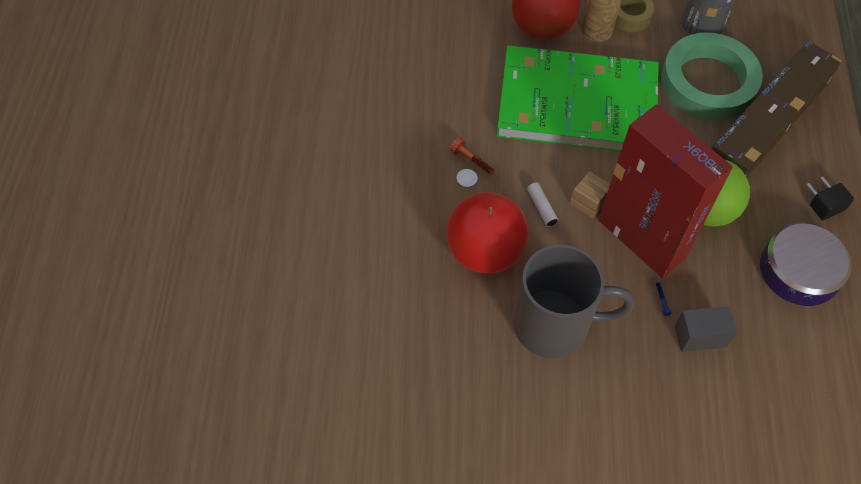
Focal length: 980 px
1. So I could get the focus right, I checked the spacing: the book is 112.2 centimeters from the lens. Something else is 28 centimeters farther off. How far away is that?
140.2 centimeters
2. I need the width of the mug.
11.2 centimeters
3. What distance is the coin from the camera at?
108.2 centimeters
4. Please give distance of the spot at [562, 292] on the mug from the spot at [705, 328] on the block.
14.6 centimeters
